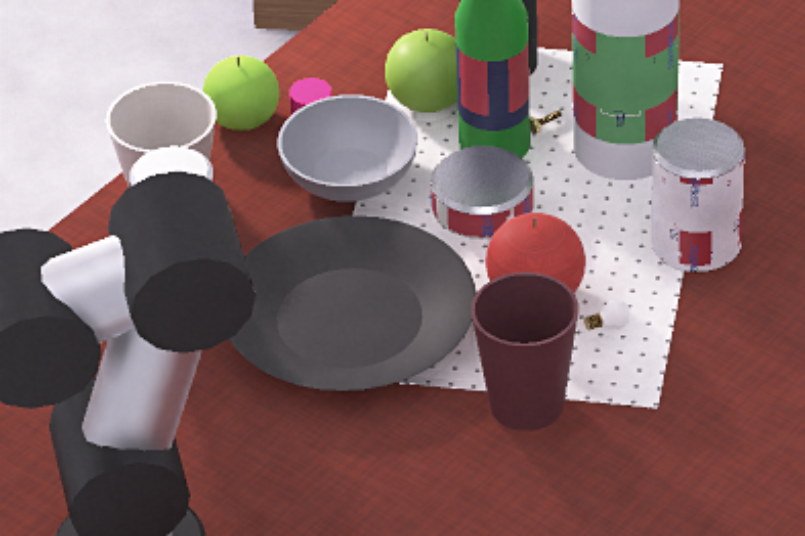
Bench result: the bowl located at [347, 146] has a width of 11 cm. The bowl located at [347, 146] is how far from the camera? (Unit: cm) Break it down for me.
True span ≈ 11.0 cm (given)
Edges: (279, 148), (416, 148)
Span in the image = 416 - 279 = 137 px
Focal length ≈ 3920 px
Depth = focal length * true span / span in the image = 3920 * 11.0 / 137 = 314.7 cm
